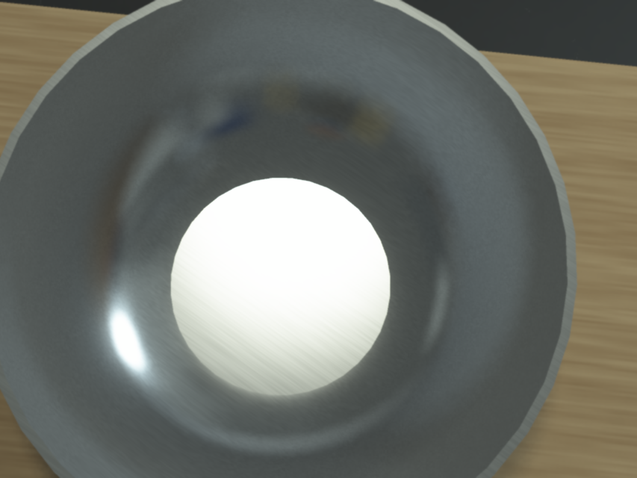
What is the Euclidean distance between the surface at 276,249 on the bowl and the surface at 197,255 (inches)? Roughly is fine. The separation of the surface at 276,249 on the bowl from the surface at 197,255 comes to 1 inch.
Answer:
1 inch
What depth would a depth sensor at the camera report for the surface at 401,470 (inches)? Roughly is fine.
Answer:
14 inches
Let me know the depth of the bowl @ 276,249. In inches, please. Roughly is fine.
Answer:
15 inches
